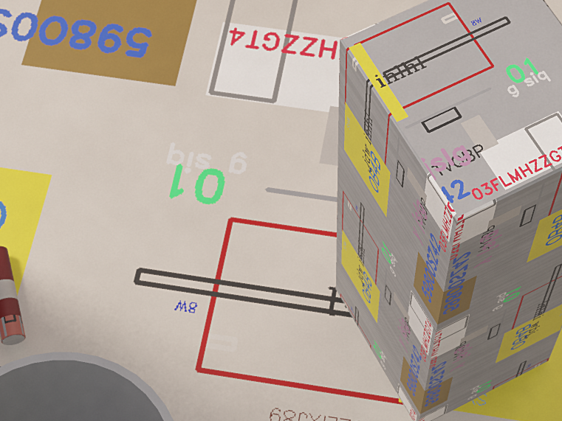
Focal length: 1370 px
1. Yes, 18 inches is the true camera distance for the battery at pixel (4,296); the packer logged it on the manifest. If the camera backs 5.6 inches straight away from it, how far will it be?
23.6 inches
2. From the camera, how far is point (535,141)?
12.4 inches
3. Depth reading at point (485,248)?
13 inches
